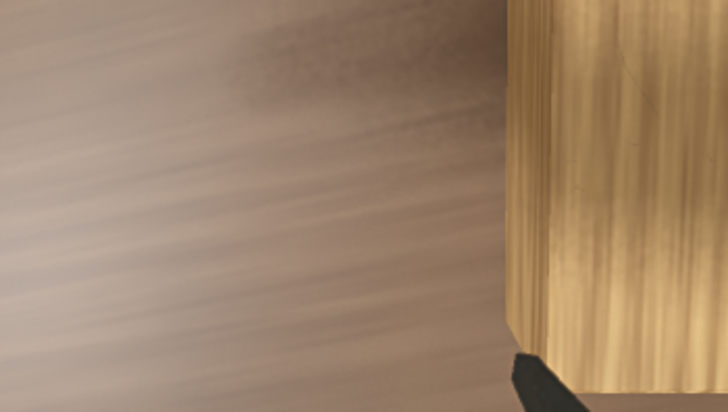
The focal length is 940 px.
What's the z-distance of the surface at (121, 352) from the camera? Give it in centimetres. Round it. 25 cm
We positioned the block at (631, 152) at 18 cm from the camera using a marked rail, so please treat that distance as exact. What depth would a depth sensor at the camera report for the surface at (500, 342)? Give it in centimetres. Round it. 24 cm
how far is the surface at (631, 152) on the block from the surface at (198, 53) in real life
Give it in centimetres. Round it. 10 cm
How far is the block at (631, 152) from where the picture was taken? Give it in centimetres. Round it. 18 cm
